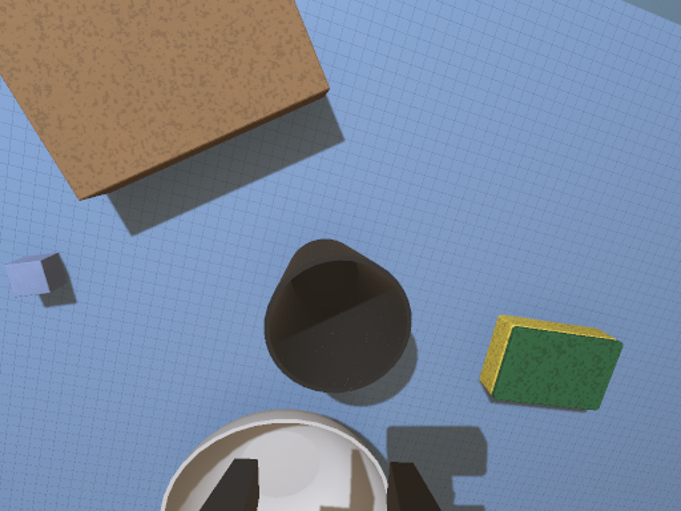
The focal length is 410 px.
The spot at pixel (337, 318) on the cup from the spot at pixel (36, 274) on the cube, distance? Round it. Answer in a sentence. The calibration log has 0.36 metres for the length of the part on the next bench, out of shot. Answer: It's about 0.22 metres.
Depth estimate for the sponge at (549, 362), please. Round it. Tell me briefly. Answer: Estimated at 0.35 metres.
